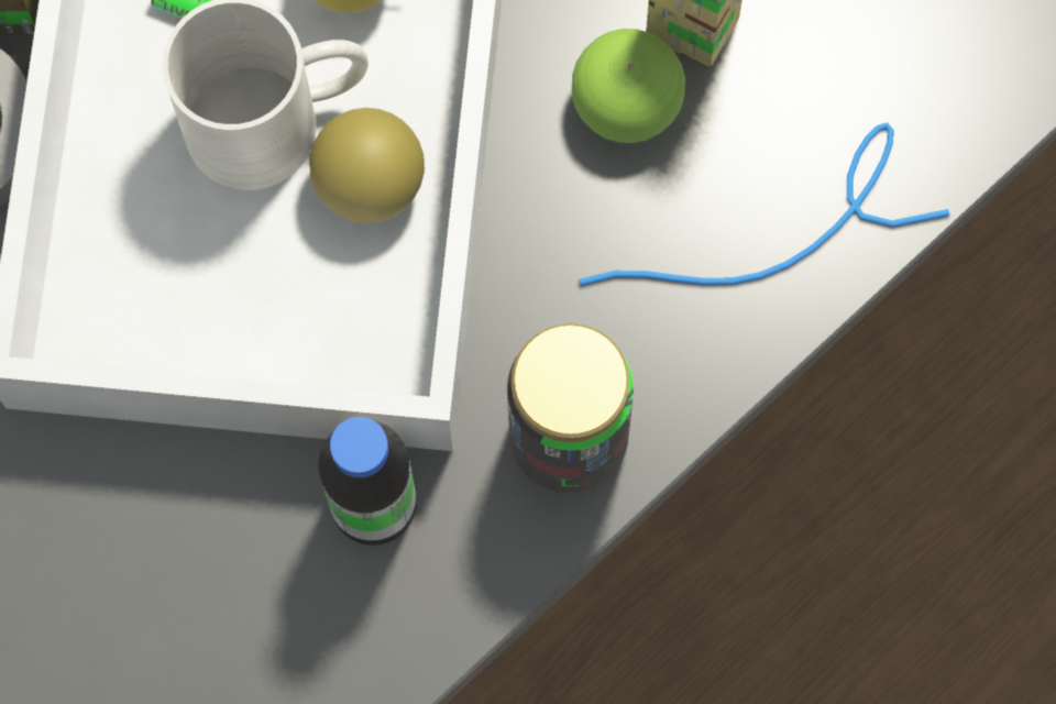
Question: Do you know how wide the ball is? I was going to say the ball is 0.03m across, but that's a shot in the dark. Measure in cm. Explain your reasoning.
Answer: Depth ≈ 180.7 cm
Edges: (326, 124), (408, 206)
Span in the image = √((408 - 326)² + (206 - 124)²) = 116 px
Focal length ≈ 3150 px
Real span = depth · span in the image / focal length = 180.7 · 116 / 3150 = 6.7 cm
